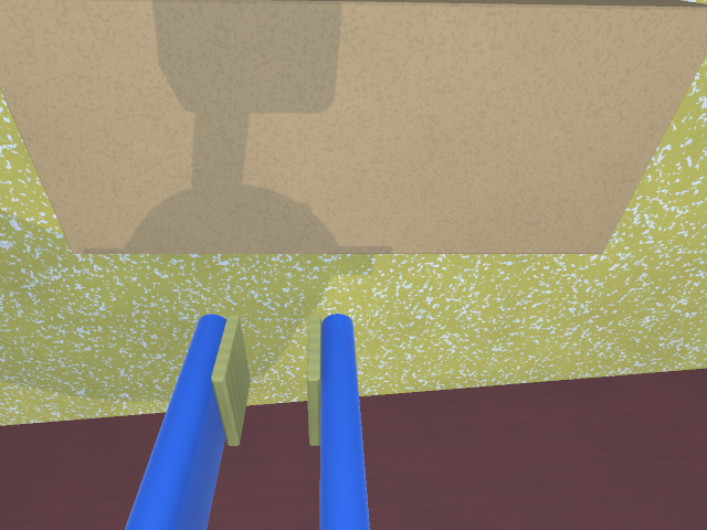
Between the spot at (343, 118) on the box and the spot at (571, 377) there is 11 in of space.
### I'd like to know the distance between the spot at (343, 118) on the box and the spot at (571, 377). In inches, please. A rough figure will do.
11 in

